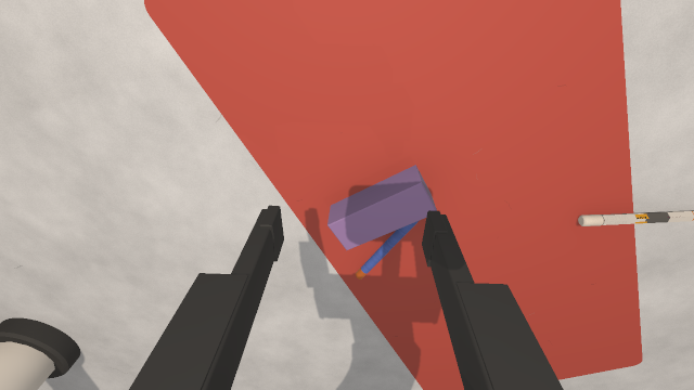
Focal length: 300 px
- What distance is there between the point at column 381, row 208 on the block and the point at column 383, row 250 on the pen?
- about 0.06m
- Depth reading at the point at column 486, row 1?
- about 0.166m
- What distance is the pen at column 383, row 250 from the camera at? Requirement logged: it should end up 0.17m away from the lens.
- about 0.253m
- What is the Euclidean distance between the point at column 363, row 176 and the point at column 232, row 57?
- about 0.116m
